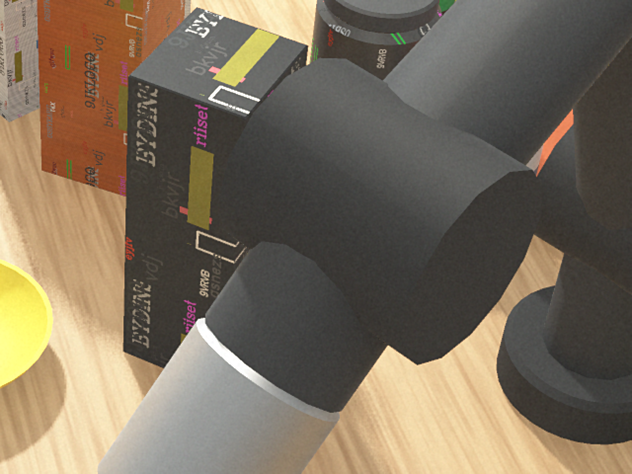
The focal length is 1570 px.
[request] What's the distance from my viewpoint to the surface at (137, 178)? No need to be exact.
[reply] Roughly 83 cm.
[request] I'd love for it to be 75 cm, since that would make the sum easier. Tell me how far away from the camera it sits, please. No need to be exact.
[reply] Roughly 83 cm.
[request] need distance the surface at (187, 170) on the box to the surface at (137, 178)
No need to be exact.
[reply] Roughly 3 cm.
